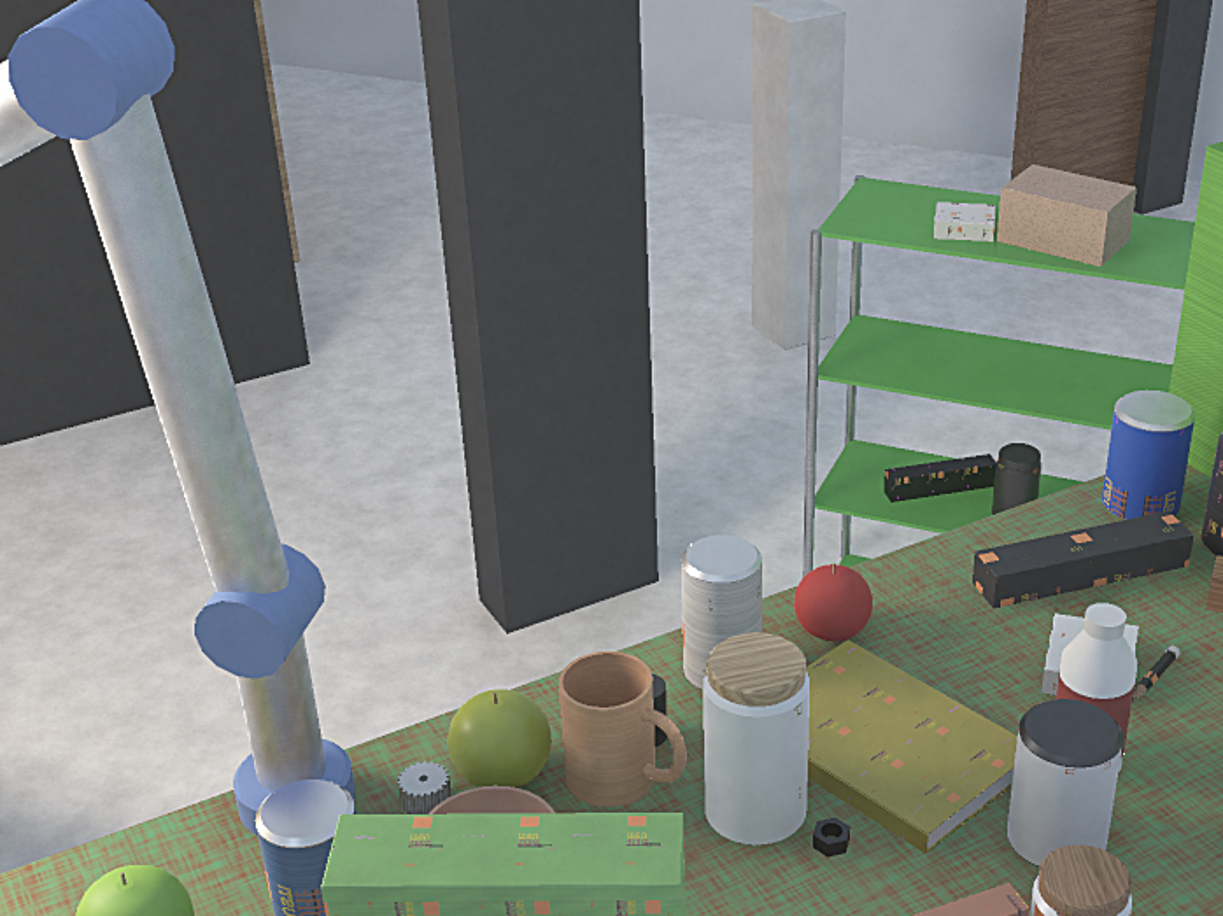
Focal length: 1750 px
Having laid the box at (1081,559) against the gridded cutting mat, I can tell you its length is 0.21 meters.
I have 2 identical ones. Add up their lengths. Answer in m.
0.42

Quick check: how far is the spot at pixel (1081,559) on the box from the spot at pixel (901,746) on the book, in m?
0.3

